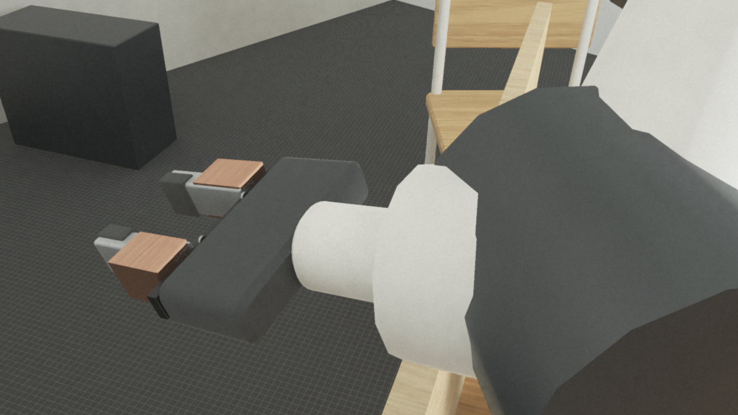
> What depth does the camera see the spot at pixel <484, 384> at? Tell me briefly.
The camera is 20.5 cm from the spot at pixel <484, 384>.
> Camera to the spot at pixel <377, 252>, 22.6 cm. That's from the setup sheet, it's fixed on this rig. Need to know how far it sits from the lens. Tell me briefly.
The camera is 22.6 cm from the spot at pixel <377, 252>.
